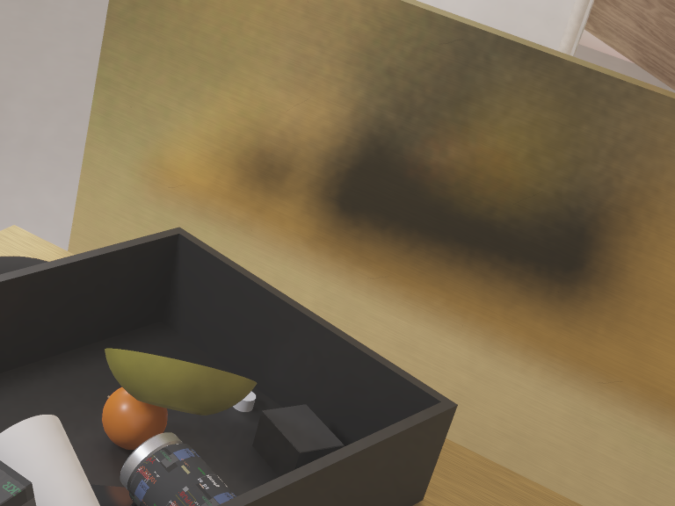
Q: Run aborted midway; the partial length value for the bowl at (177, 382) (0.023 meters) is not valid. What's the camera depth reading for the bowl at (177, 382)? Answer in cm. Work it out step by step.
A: Physical size: about 12.6 cm
Edges: (111, 370), (242, 399)
Size in pixels = sqrt((242 - 111)^2 + (399 - 370)^2) = 134 px
Focal length: about 1360 px
Depth = focal length * physical size / size in pixels = 1360 * 12.6 / 134 = 127.9 cm
